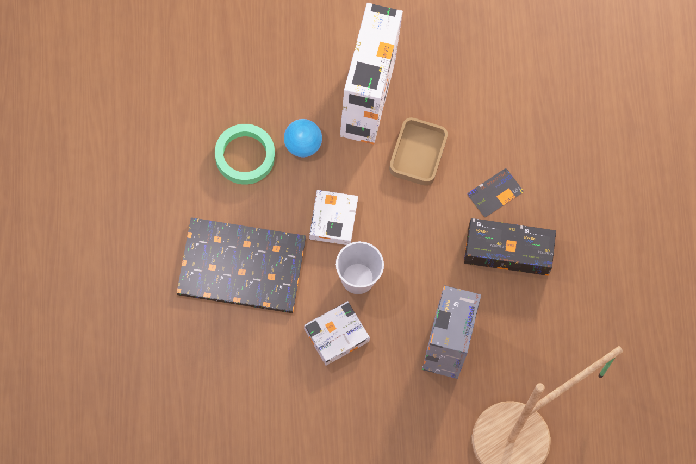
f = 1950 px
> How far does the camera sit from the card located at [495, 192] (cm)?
341 cm
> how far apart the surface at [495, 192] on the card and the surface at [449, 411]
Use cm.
40 cm
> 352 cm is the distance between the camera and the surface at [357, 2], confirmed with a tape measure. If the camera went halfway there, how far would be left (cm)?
176 cm
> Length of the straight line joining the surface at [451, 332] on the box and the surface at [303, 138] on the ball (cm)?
46 cm
